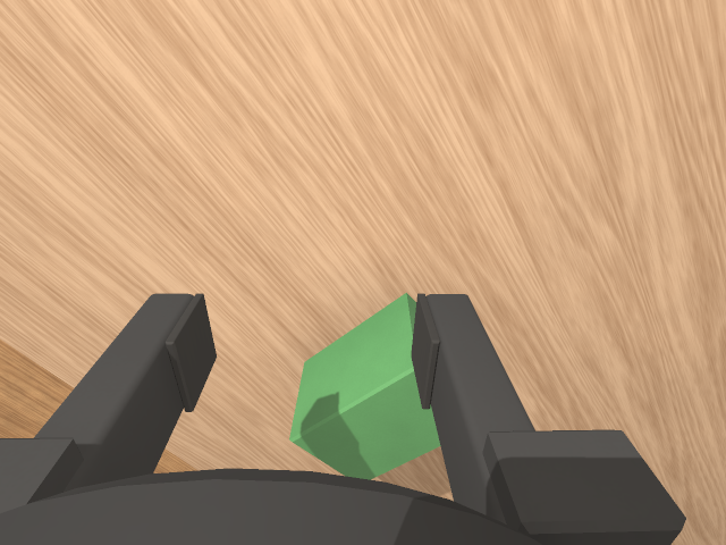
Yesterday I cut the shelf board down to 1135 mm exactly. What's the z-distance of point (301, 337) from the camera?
225 mm

